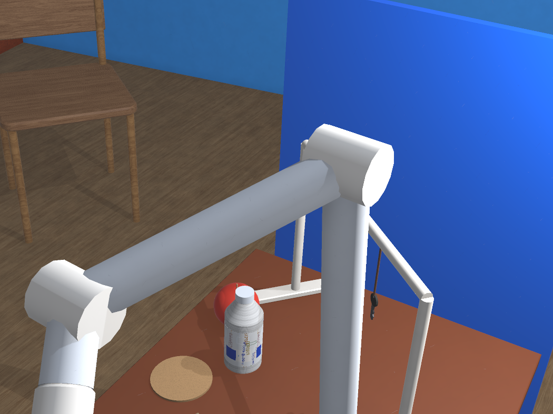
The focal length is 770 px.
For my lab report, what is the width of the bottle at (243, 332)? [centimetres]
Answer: 6 cm
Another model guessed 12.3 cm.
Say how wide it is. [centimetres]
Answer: 6 cm
